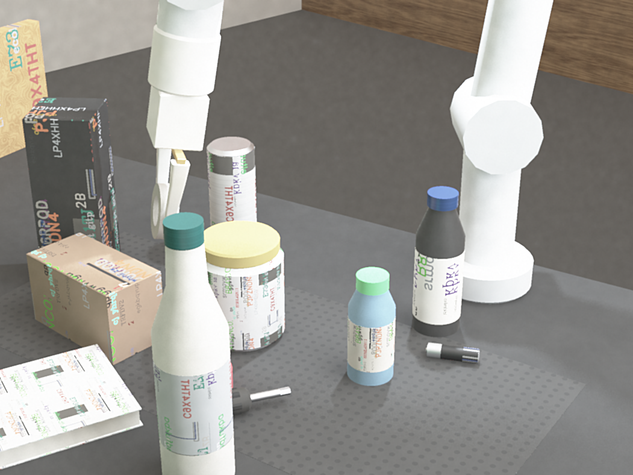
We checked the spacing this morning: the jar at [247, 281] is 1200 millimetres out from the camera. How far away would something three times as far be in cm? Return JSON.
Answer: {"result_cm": 360}
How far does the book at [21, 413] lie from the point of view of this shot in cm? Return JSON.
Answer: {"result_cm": 110.3}
